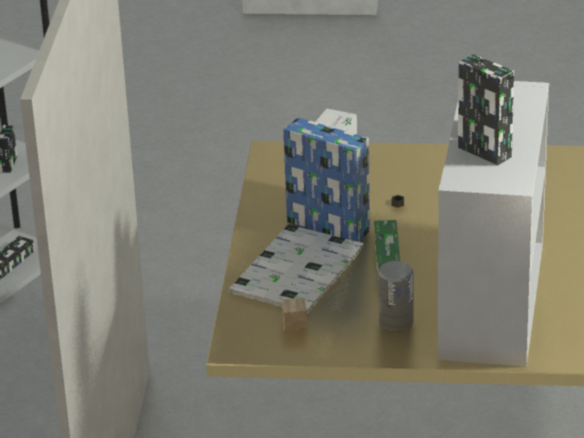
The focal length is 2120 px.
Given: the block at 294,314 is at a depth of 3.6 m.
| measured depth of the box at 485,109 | 3.38 m |
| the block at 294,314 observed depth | 3.6 m |
